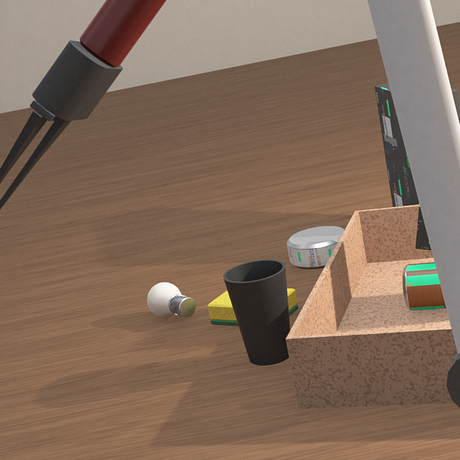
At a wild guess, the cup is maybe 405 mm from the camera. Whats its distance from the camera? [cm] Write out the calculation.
Real span: about 5.8 cm
Endpoints: (235, 314), (288, 310)
Span in pixels = sqrt((288 - 235)^2 + (314 - 310)^2) = 53 px
Focal length: about 1030 px
Distance from the camera = focal length * real span / span in pixels = 1030 * 5.8 / 53 = 112.7 cm
